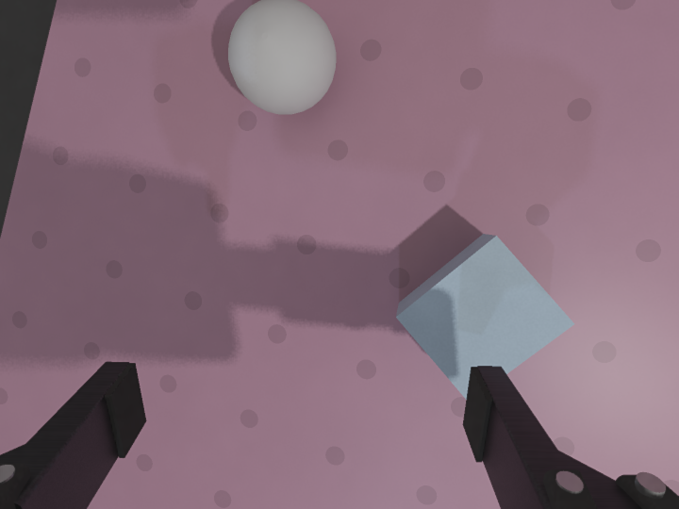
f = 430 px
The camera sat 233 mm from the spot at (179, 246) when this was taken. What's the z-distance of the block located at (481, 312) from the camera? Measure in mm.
The depth is 175 mm.

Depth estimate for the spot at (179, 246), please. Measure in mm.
The depth is 233 mm.

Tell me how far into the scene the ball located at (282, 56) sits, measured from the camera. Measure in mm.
That's 170 mm.

